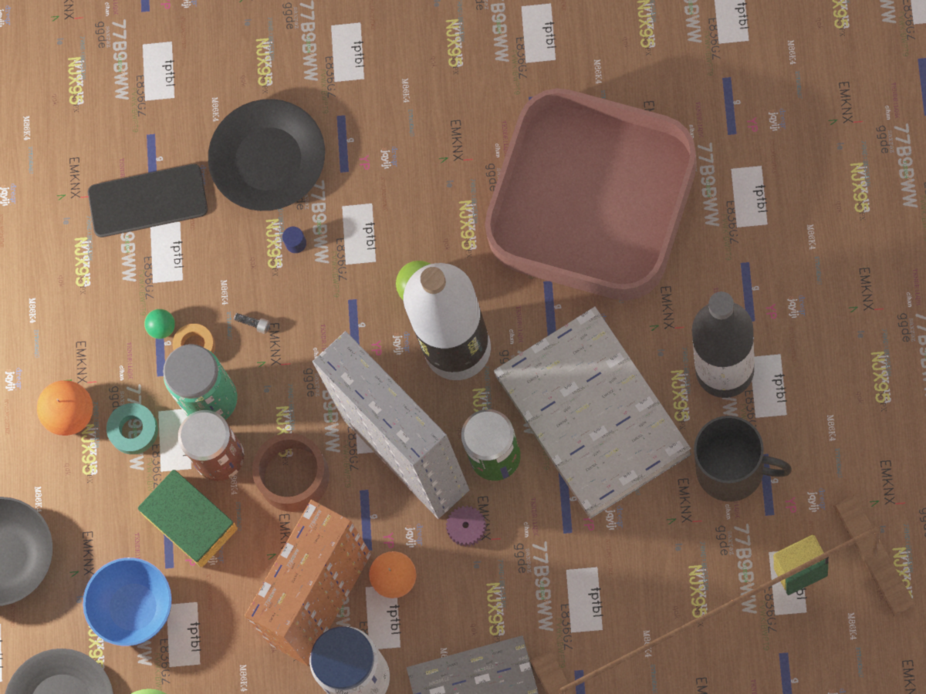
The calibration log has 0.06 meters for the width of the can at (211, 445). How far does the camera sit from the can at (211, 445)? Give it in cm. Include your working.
True size = 6.0 cm (given)
Opposite edges: (191, 460), (231, 430)
Apparent size = sqrt((231 - 191)^2 + (460 - 430)^2) = 50 px
Focal length: about 3090 px
Distance = focal length * true size / apparent size = 3090 * 6.0 / 50 = 370.8 cm
